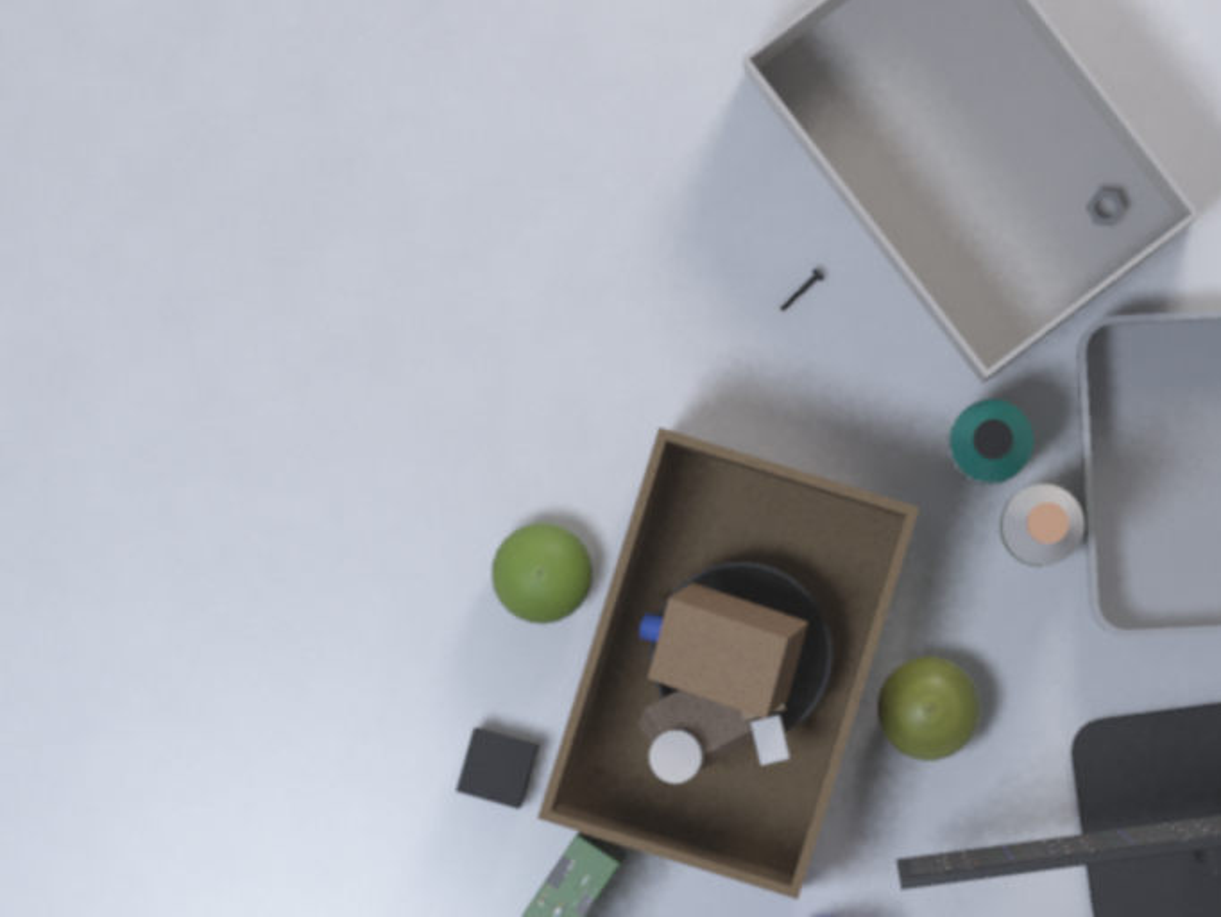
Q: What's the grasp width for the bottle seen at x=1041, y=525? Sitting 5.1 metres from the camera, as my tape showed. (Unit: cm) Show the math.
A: Distance ~ 510.0 cm (your figure)
Opposite edges: (1003, 545), (1078, 507)
Size in the image = sqrt((1078 - 1003)**2 + (545 - 507)**2) = 84 px
Focal length ~ 5680 px
Physical size = distance * size in the image / focal length = 510.0 * 84 / 5680 = 7.5 cm
